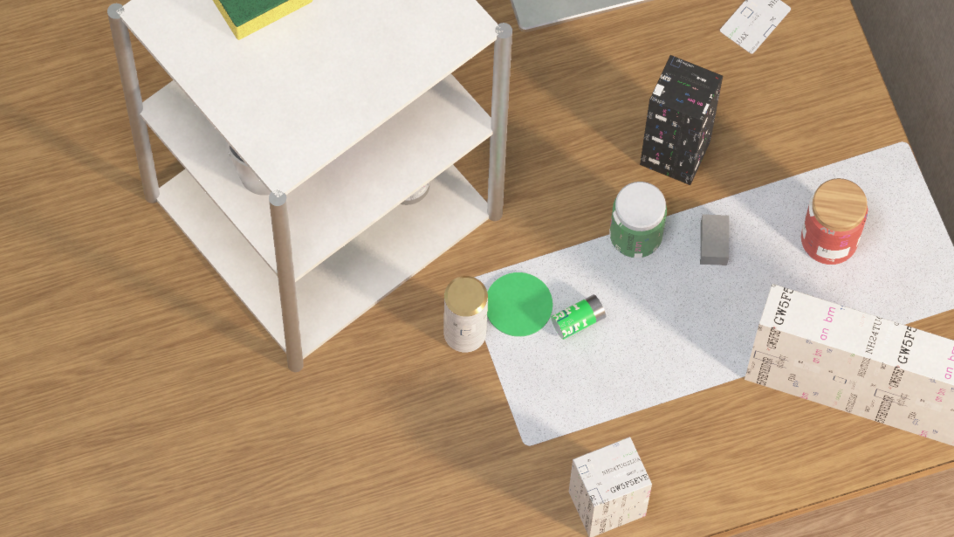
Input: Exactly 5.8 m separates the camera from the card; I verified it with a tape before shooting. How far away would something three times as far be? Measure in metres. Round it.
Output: 17.4 m
